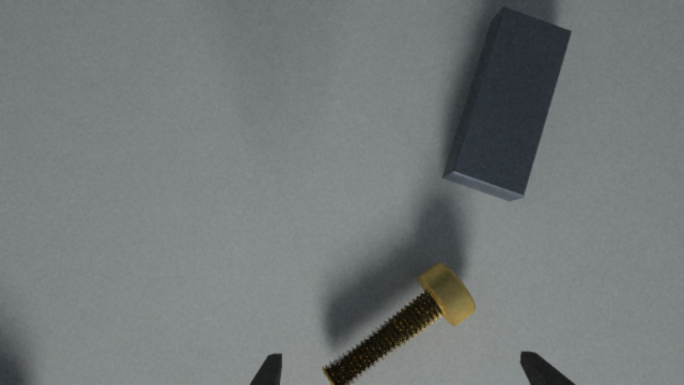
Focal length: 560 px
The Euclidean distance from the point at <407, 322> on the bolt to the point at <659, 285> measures 11cm.
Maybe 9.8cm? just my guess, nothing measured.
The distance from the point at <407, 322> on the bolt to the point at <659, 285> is 11cm.
